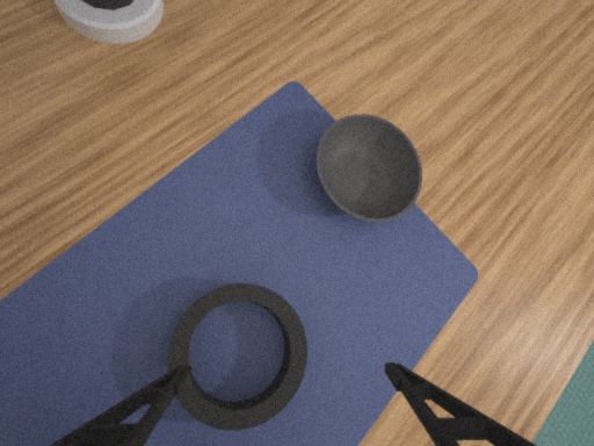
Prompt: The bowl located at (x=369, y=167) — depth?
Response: 13.5 inches.

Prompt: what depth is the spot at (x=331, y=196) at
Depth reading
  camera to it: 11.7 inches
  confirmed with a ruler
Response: 11.7 inches.

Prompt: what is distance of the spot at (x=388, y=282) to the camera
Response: 12.8 inches.

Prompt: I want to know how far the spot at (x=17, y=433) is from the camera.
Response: 9.3 inches.

